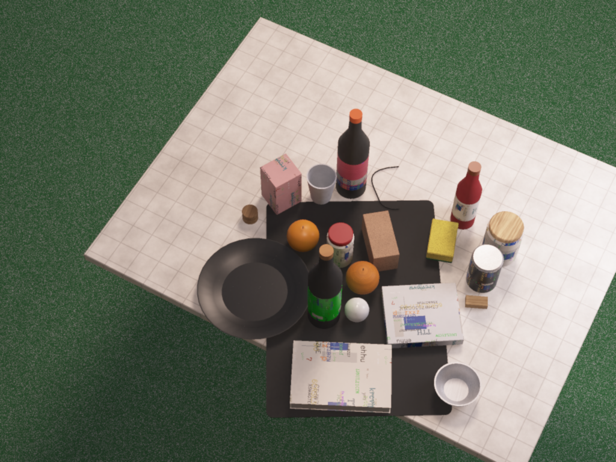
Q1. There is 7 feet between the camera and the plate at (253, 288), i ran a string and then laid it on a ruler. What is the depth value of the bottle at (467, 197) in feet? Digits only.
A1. 7

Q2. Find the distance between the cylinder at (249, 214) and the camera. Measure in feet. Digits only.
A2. 7

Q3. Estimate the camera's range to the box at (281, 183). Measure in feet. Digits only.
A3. 7

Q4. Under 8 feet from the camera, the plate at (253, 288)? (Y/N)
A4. Y

